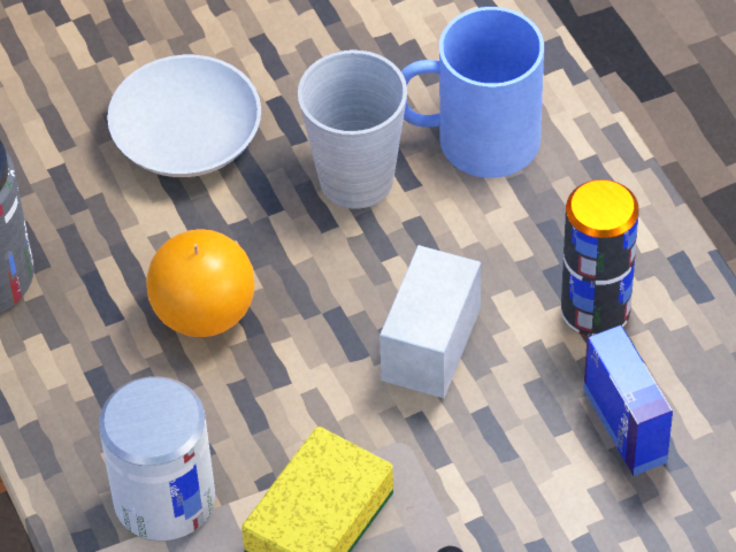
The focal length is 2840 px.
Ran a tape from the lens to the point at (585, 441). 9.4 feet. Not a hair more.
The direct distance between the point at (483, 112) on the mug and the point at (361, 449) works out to 1.3 feet.
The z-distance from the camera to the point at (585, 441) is 9.4 feet.
